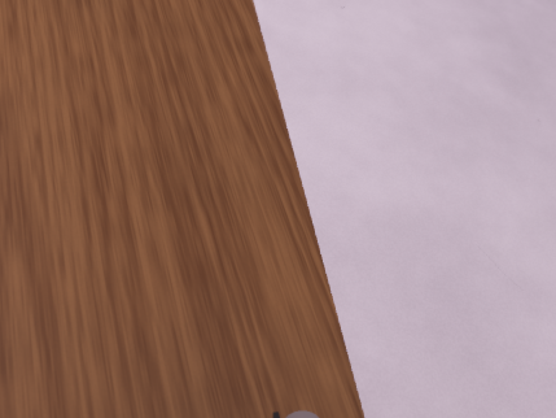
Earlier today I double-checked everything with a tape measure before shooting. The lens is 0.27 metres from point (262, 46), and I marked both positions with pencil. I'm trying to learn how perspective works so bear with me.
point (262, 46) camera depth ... 0.27 metres
